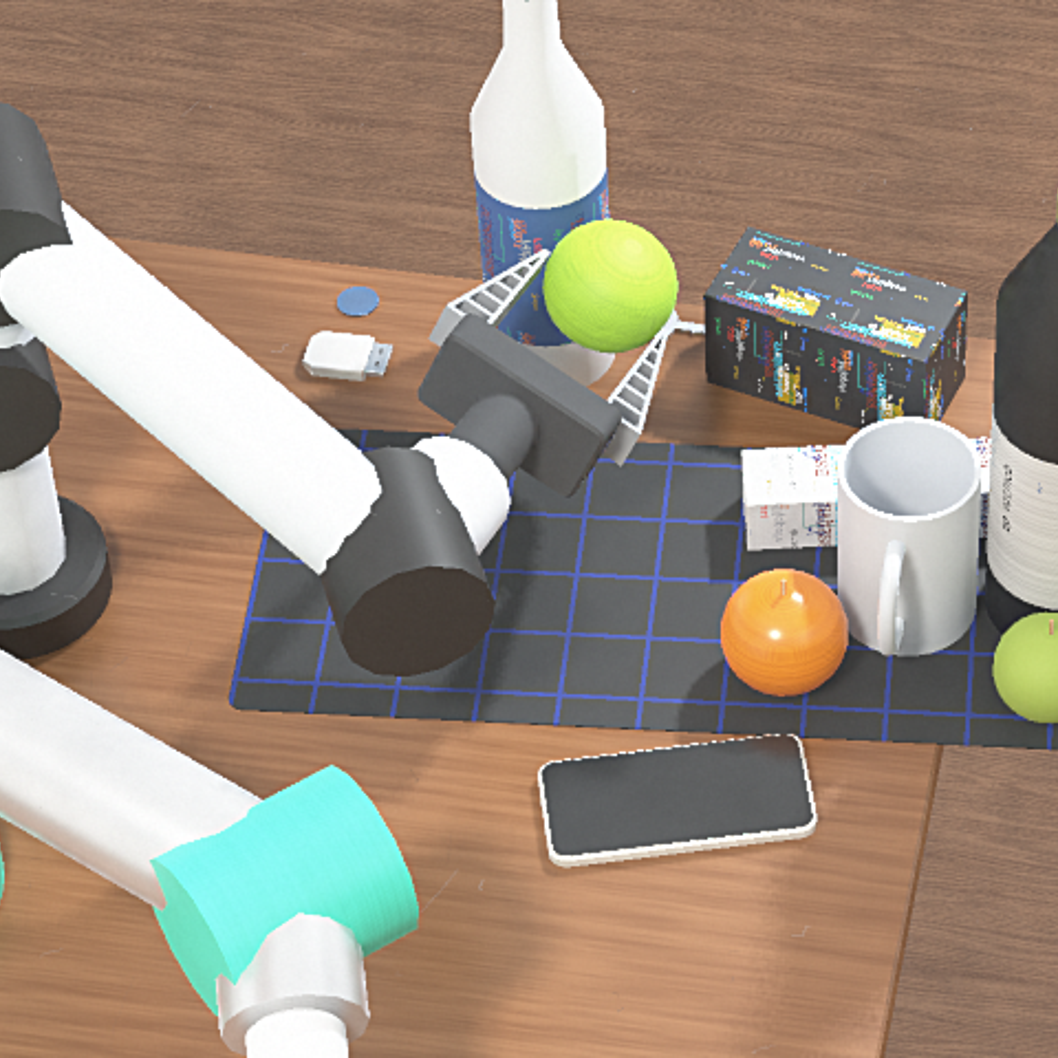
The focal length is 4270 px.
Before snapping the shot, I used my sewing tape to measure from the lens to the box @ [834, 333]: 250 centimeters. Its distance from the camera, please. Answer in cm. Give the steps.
Depth ≈ 250.0 cm (given)
Answer: 250.0 cm
